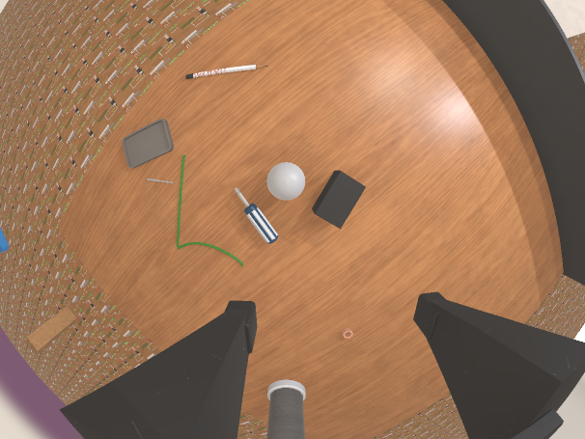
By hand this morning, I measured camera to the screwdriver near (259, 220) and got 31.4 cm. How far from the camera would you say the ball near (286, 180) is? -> The depth is 27.6 cm.
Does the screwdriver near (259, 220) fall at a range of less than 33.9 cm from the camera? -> Yes.
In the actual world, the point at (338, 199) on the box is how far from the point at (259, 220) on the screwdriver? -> Straight line: 10.3 cm.
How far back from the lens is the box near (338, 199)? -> The depth is 28.8 cm.
